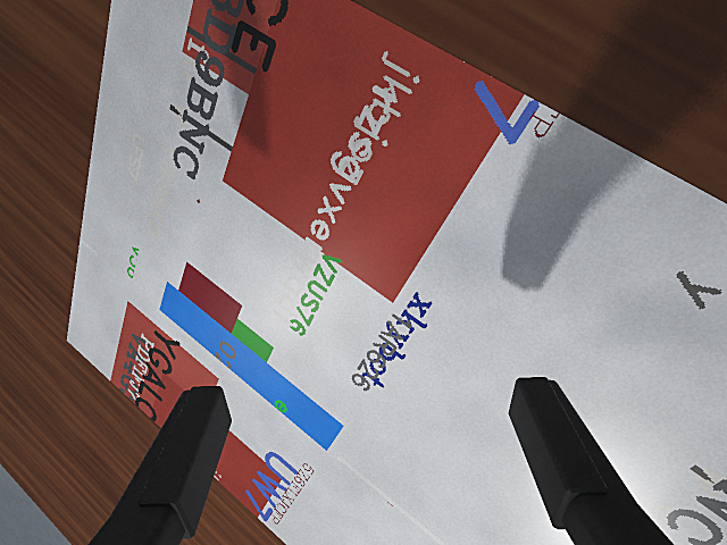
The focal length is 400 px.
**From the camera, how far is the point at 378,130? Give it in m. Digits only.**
0.116

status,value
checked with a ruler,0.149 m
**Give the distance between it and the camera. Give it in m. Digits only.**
0.149

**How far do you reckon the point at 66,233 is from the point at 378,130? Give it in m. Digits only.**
0.219

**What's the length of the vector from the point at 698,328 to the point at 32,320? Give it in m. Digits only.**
0.395

